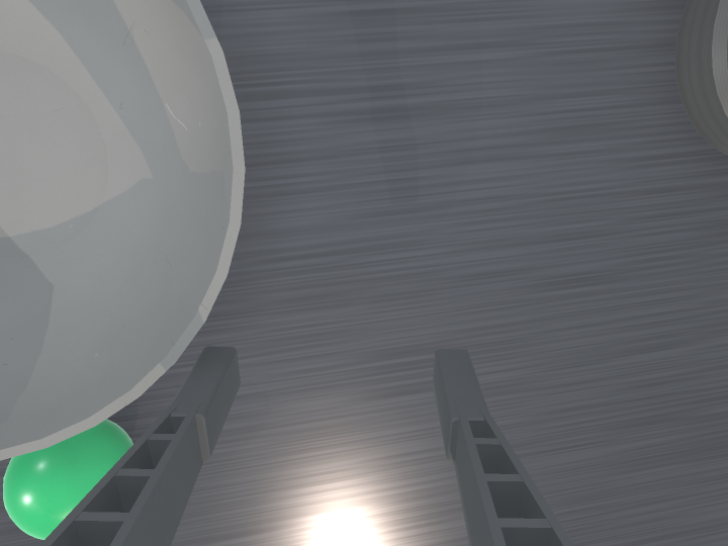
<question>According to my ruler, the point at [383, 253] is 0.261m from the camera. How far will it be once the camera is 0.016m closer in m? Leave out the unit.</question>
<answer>0.245</answer>
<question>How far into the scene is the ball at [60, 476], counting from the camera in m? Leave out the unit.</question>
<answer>0.209</answer>
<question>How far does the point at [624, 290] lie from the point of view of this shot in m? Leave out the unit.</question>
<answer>0.287</answer>
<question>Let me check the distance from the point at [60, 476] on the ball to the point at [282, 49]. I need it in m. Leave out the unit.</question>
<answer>0.214</answer>
